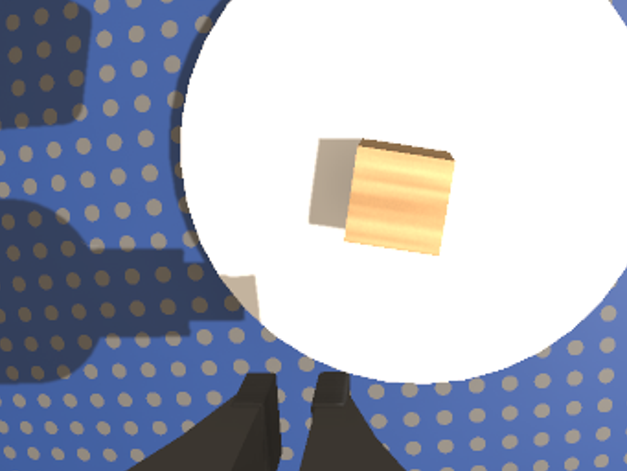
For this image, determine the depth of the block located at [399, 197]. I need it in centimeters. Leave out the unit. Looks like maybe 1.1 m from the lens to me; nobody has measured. 20.4
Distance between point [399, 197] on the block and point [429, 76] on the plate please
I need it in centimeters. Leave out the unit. 4.5
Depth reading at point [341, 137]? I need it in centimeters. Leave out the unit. 23
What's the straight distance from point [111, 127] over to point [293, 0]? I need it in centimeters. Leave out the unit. 7.7
